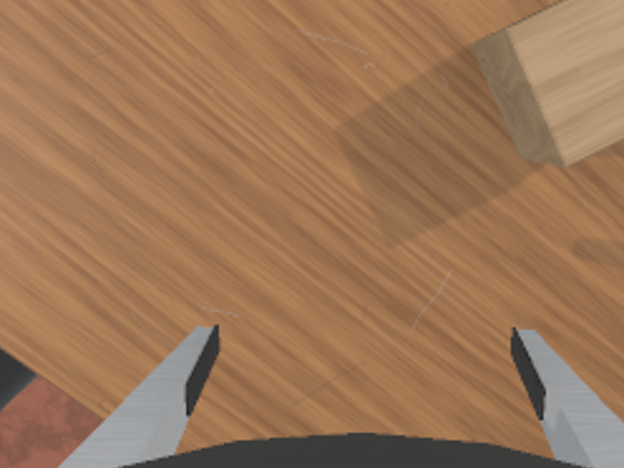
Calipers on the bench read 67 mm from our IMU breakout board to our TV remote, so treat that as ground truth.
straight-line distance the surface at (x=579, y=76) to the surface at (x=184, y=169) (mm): 127
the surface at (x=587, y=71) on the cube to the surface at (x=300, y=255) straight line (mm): 108
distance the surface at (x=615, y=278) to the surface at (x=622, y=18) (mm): 96
